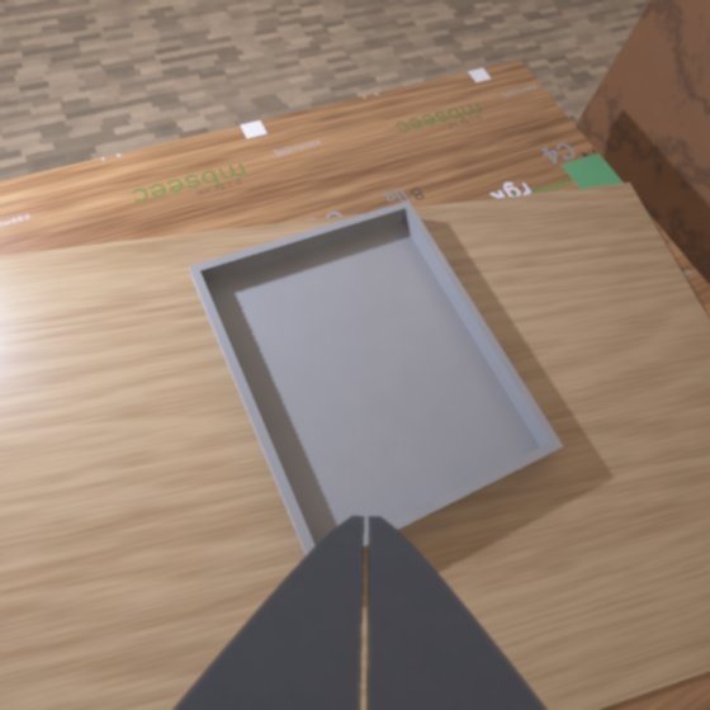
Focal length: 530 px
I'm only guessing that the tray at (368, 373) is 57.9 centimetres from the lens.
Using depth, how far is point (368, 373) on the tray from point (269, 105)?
125.6 centimetres
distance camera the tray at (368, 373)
39.7 centimetres
